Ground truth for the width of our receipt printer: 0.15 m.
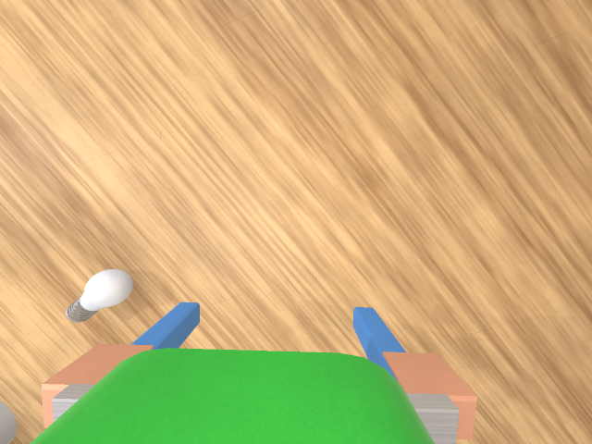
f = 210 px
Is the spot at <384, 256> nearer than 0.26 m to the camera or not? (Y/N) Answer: Y
